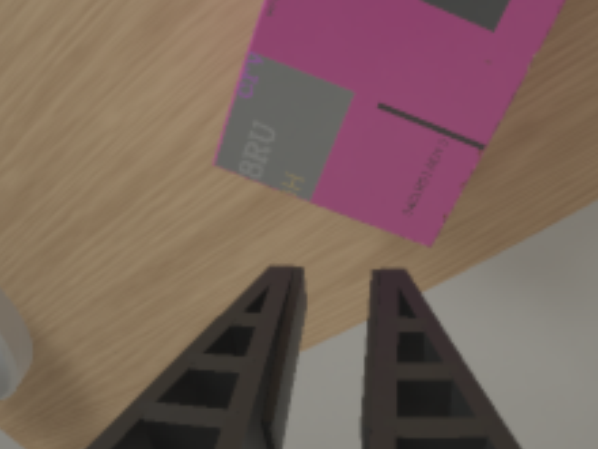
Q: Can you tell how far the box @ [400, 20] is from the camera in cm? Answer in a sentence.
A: The camera is separated from the box @ [400, 20] by 13.9cm.
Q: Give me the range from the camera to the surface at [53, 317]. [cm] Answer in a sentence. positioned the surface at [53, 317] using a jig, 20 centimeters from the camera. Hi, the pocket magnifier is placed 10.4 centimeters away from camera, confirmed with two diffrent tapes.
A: The camera is separated from the surface at [53, 317] by 20cm.
